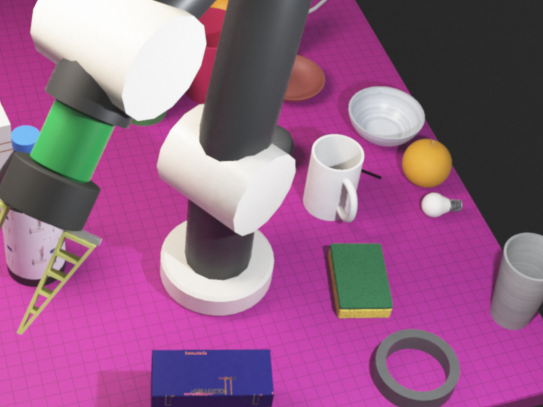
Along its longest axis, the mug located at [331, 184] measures 112 millimetres.
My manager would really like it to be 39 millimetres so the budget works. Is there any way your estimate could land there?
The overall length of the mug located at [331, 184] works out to 112 millimetres.
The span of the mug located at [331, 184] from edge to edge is 65 millimetres.
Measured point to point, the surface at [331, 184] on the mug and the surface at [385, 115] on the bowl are 234 millimetres apart.
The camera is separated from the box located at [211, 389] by 1165 millimetres.
